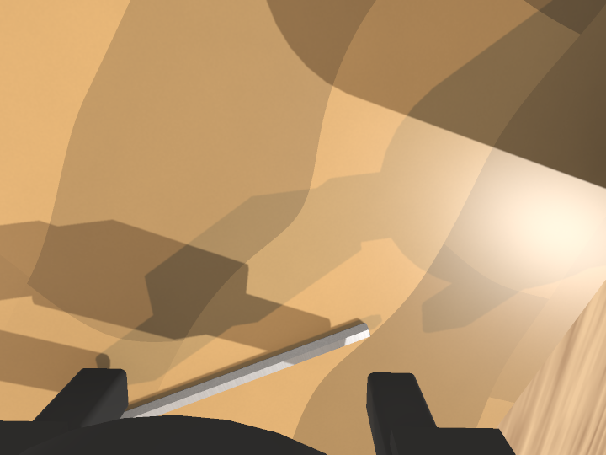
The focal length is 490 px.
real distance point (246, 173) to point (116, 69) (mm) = 42
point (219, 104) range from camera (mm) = 130
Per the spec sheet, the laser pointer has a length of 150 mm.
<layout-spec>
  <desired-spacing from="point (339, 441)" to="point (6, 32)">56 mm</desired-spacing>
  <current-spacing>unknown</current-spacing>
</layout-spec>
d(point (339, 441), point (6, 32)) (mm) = 158
